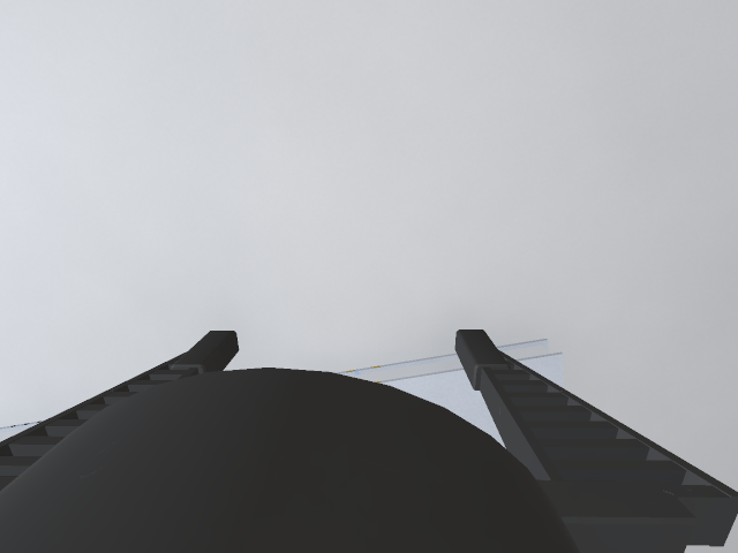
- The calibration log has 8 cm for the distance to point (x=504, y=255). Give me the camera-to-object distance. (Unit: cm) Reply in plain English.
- That's given as 8 cm.
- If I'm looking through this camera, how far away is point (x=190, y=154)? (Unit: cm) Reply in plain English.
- 7.4 cm.
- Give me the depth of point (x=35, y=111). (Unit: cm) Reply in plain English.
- It's 7.1 cm away.
